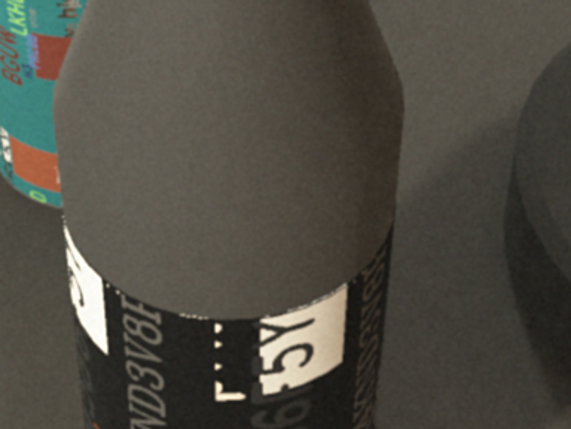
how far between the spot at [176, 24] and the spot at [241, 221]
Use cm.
3.4
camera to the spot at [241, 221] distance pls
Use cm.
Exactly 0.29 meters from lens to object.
29
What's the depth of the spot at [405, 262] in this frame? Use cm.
46.6
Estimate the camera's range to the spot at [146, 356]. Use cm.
32
